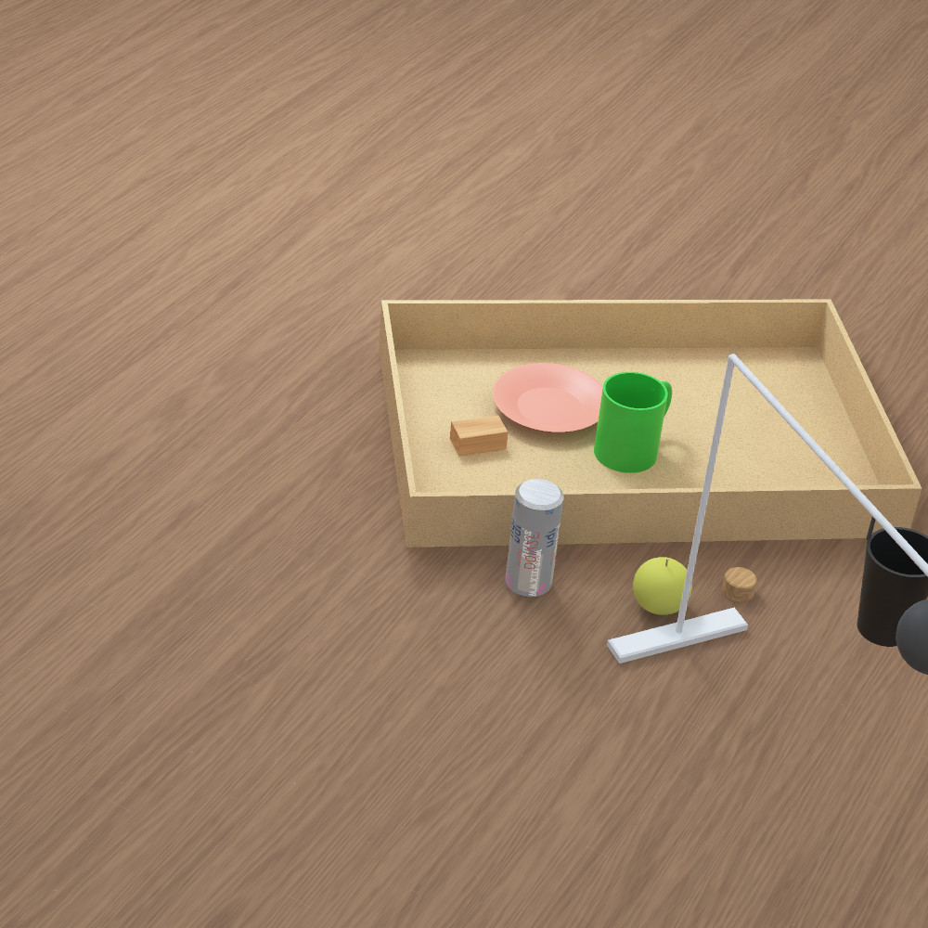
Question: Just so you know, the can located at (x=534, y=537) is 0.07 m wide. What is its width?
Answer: 0.07 m

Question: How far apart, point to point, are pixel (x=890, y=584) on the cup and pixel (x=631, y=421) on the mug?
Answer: about 0.88 m

